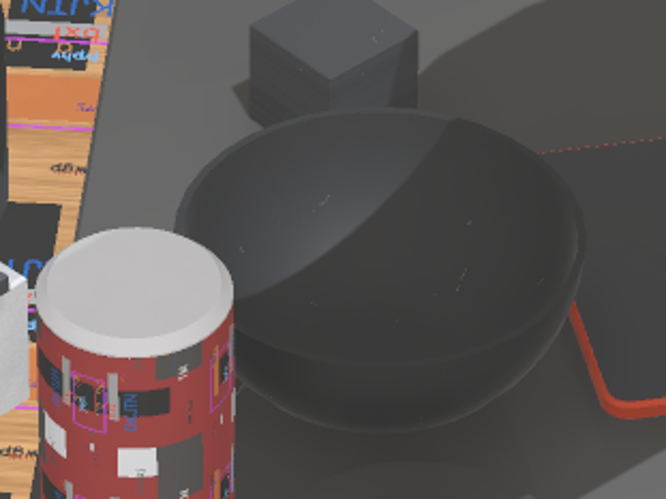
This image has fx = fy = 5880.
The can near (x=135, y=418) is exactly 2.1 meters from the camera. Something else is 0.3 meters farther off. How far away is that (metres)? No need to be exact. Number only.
2.4
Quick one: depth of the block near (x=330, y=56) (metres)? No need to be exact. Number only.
2.3
